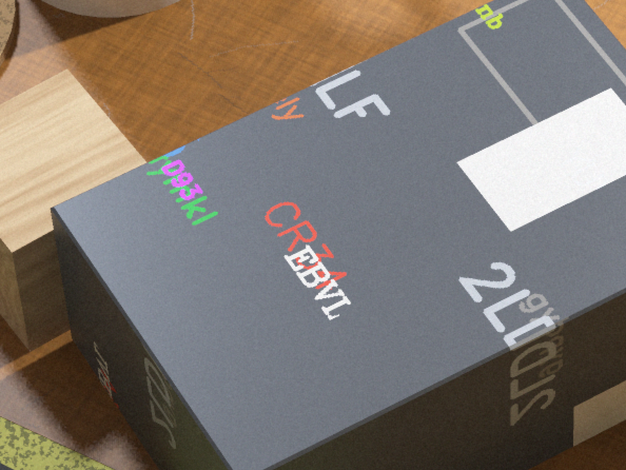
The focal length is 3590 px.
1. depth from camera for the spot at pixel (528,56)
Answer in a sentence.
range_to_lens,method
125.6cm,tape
The stated value is 125.6cm.
